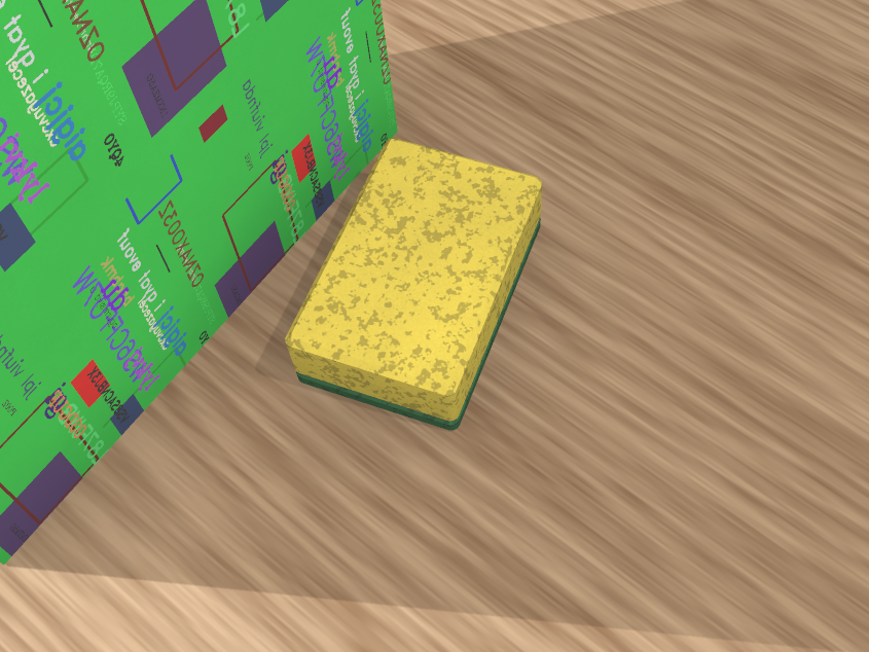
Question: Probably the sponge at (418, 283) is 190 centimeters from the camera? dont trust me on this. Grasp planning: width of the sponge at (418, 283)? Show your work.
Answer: Depth ~ 36.2 cm
Edges: (333, 244), (504, 314)
Apparent span = sqrt((504 - 333)**2 + (314 - 244)**2) = 185 px
Focal length ~ 1120 px
Physical span = depth * apparent span / focal length = 36.2 * 185 / 1120 = 6.0 cm
